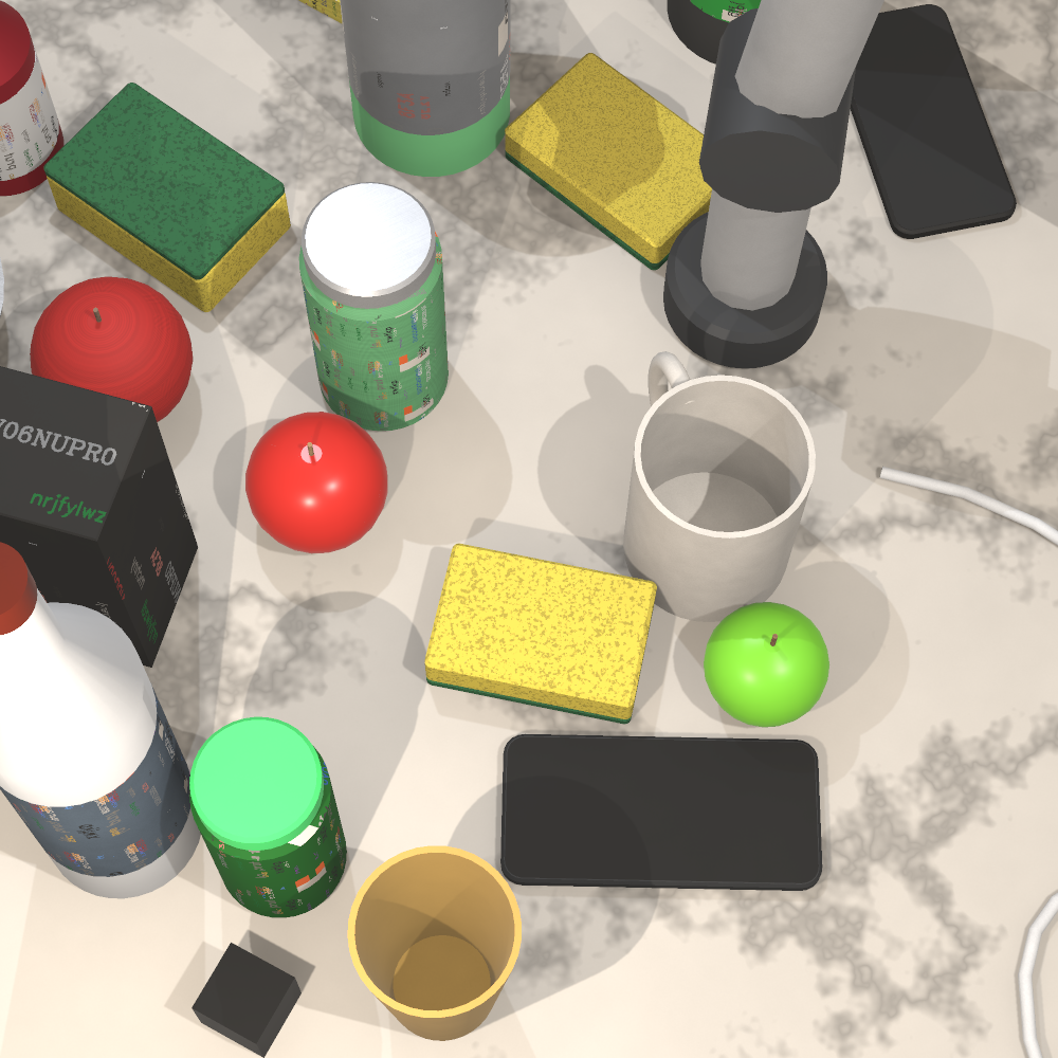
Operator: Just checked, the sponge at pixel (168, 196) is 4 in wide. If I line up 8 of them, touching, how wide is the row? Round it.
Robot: 32 in
